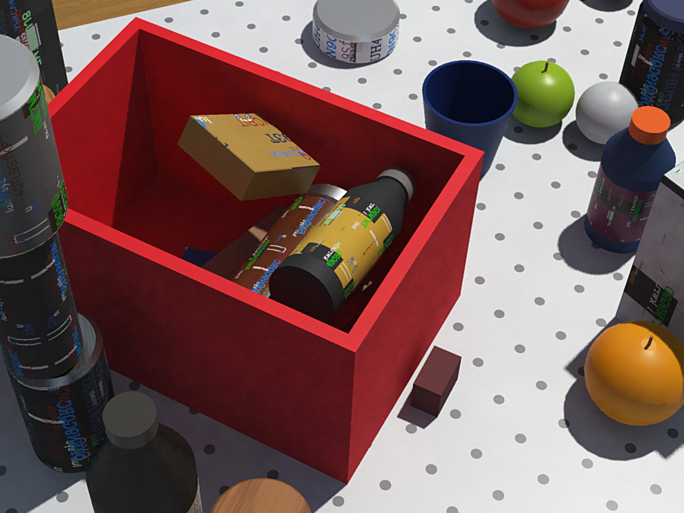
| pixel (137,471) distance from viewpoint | 698 mm |
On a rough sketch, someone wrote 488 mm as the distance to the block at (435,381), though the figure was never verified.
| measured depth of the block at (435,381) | 914 mm |
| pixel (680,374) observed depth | 885 mm |
